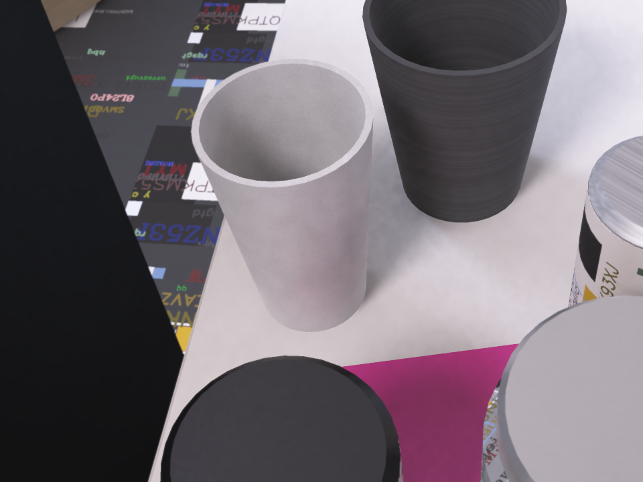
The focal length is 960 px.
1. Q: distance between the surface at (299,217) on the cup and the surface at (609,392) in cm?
15.5 cm
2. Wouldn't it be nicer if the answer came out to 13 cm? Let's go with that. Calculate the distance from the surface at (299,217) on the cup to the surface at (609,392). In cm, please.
15.5 cm
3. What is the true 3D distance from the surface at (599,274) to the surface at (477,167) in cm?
13 cm
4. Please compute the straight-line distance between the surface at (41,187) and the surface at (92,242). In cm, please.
10.2 cm
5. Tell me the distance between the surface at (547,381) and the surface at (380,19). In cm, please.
23.2 cm
